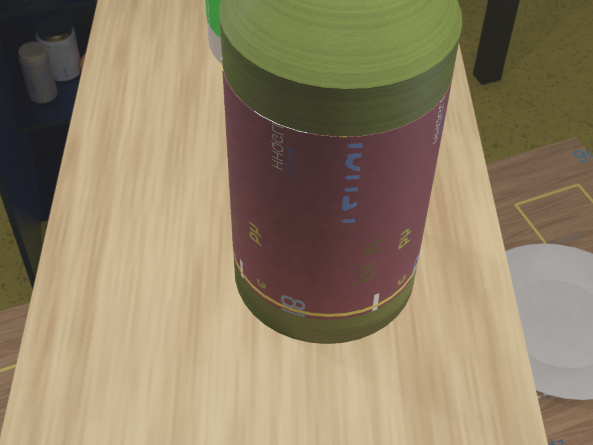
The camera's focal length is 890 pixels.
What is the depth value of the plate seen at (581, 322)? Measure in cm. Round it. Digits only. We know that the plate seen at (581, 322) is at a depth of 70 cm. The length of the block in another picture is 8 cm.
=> 70
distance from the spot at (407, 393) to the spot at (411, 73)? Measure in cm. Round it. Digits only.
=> 9
